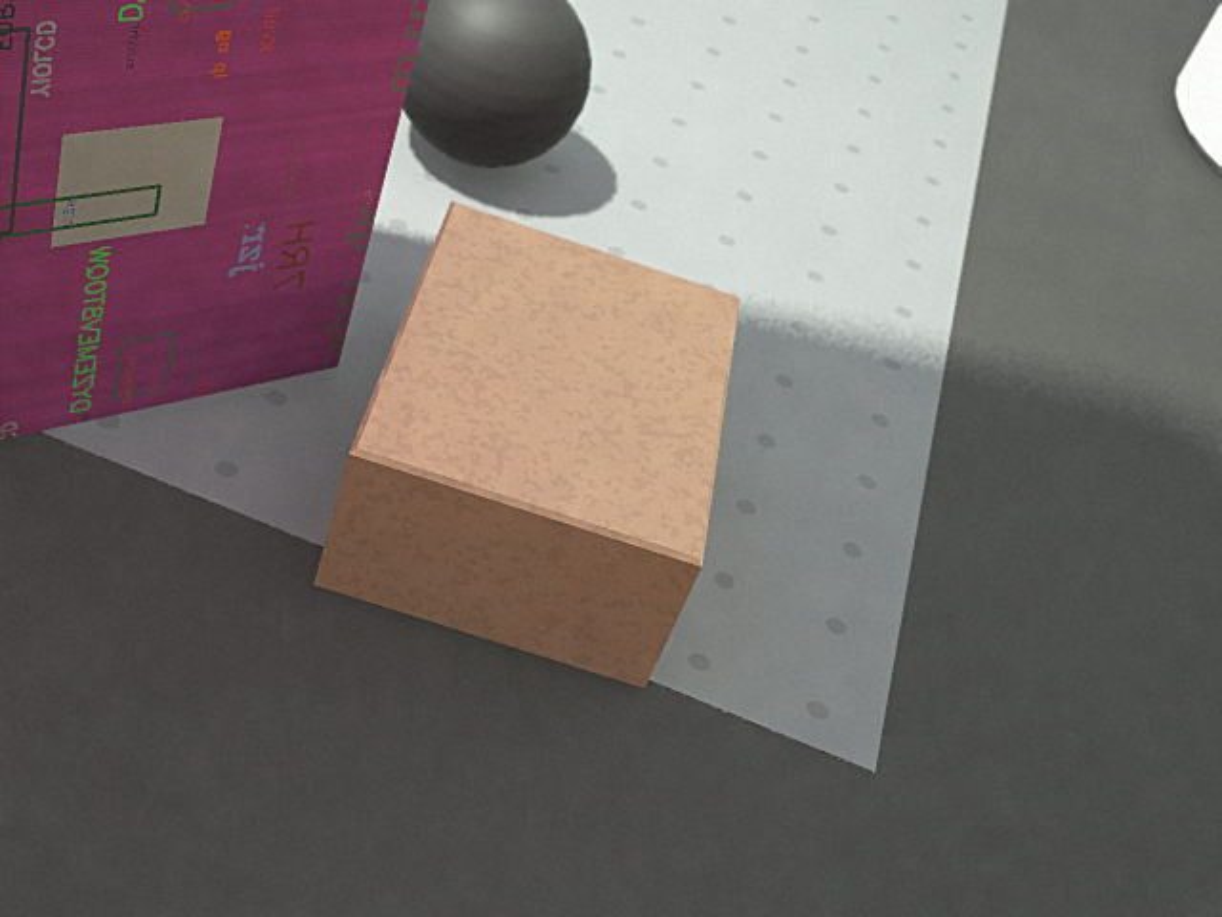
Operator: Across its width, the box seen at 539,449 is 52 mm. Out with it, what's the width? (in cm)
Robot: 5.2 centimetres wide.
